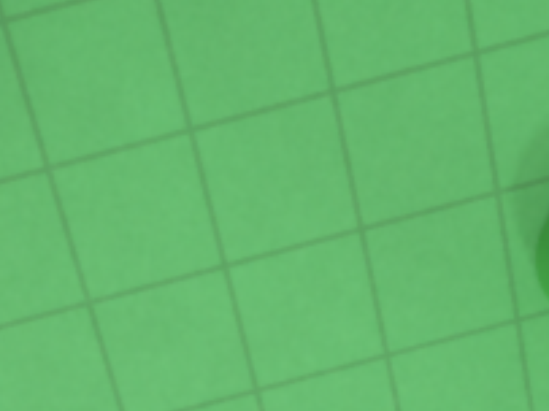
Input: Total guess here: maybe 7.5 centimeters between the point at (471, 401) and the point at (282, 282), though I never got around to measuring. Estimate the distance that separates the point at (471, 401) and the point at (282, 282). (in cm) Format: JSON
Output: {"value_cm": 5.6}
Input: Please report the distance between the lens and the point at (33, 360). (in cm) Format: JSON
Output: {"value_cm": 20.4}
